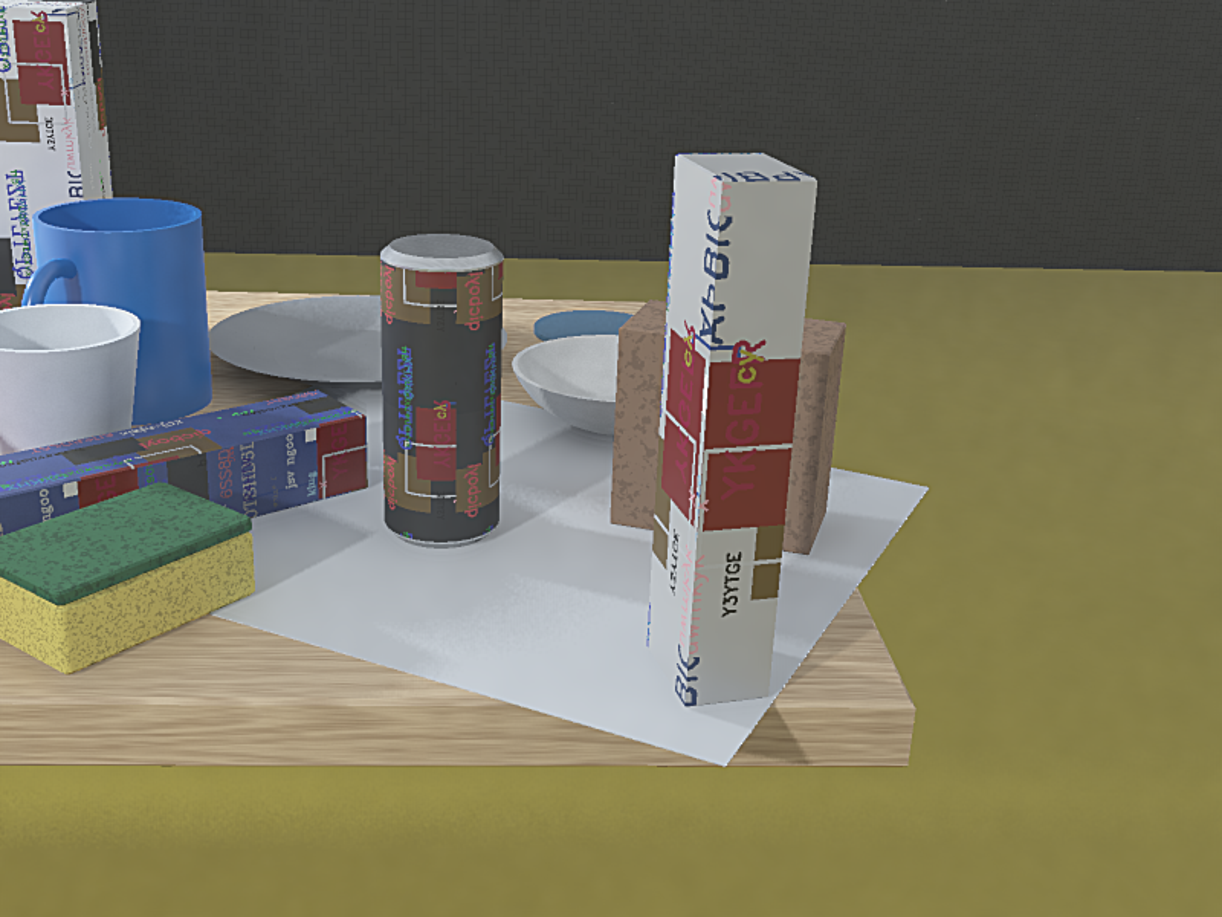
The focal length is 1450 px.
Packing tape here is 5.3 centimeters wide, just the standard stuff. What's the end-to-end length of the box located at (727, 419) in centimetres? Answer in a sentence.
I'd say 20 centimeters.
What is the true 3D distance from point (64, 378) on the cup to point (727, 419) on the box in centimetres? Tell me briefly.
Approximately 33 centimeters.
